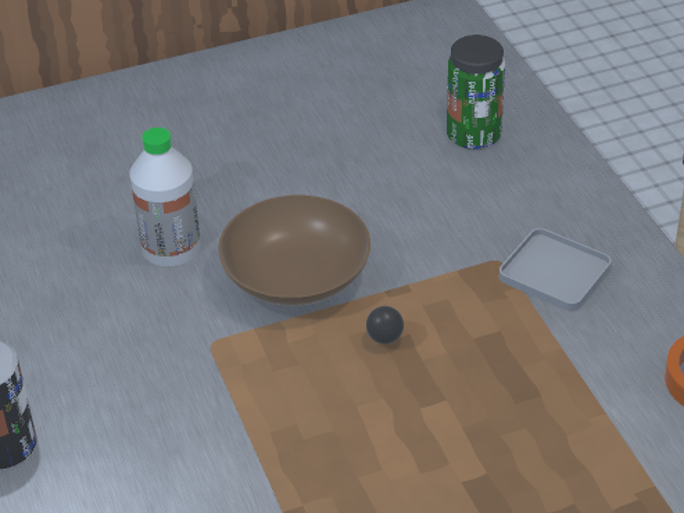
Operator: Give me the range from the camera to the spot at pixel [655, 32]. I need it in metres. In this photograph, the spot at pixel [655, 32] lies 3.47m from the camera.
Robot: 3.47m
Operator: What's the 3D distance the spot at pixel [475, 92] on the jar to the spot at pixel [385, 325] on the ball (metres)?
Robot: 0.34m
